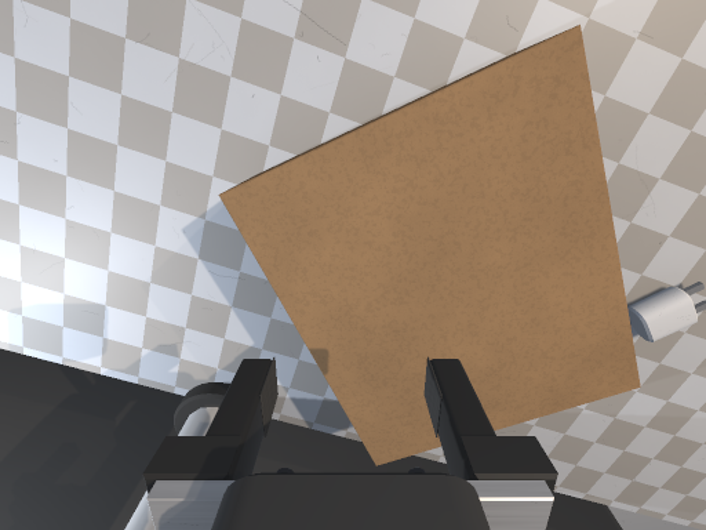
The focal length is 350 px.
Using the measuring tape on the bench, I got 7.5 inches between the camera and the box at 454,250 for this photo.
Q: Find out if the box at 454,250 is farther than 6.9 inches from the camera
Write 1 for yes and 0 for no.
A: 1
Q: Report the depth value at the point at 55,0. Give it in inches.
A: Roughly 8.3 inches.
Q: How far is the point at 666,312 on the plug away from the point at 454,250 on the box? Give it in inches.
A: Roughly 7.9 inches.
